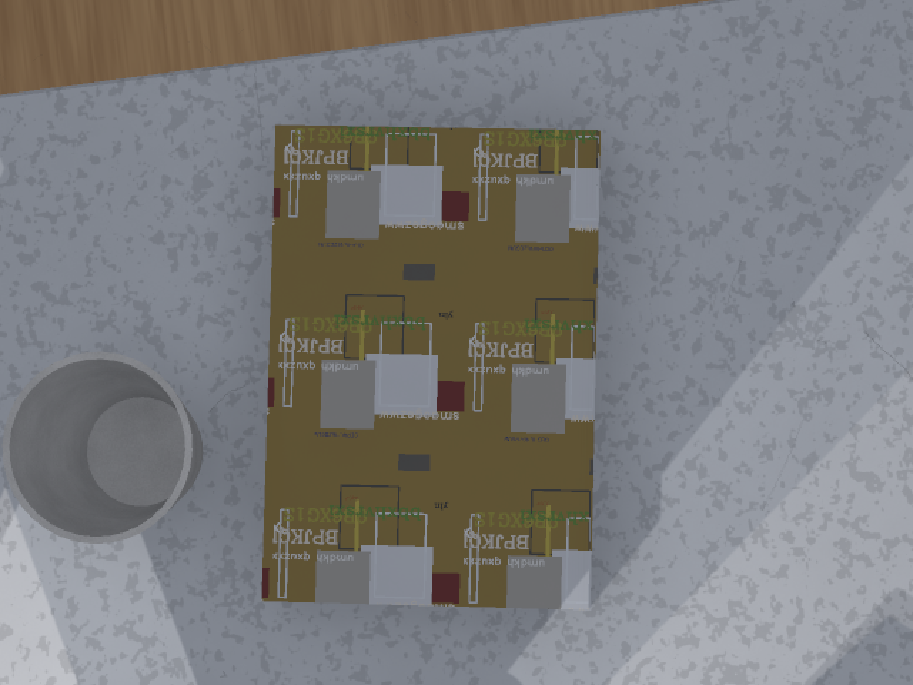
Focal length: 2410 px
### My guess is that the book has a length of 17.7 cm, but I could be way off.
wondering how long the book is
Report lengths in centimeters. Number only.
21.5

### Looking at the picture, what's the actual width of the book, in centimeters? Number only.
14.8

